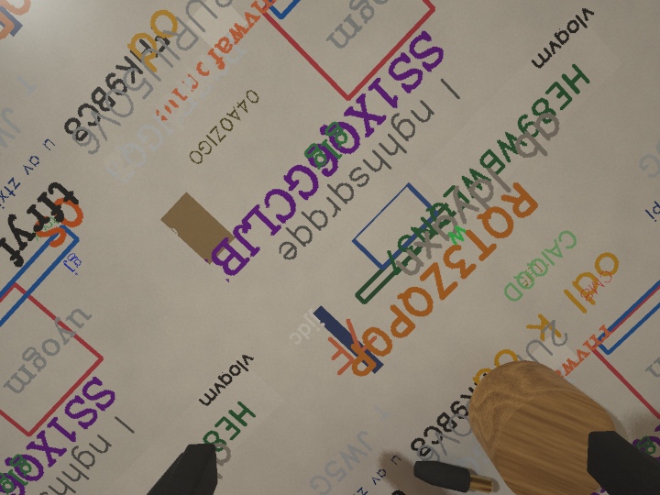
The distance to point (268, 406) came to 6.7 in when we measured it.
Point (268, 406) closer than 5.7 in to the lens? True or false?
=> False
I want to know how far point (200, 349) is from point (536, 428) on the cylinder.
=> About 5 in
